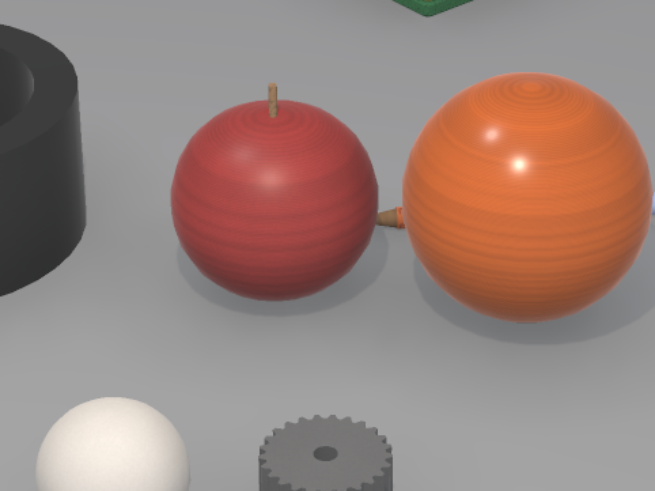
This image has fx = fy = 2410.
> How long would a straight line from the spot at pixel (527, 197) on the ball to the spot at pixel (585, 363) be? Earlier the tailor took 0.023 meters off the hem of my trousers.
0.058 meters.
